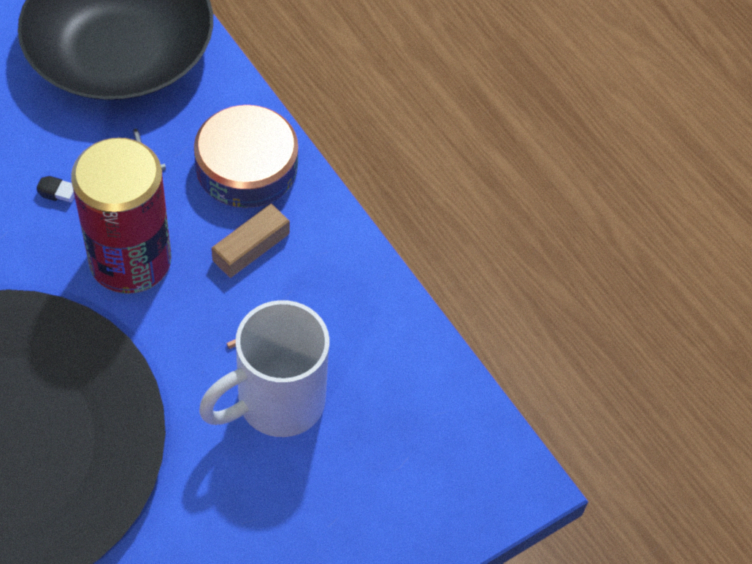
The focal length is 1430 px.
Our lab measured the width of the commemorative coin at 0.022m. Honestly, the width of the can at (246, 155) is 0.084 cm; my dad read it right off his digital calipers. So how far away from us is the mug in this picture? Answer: around 1.084m
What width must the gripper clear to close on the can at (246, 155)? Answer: About 0.084m, going by the photo. Is 0.084 cm a typo?
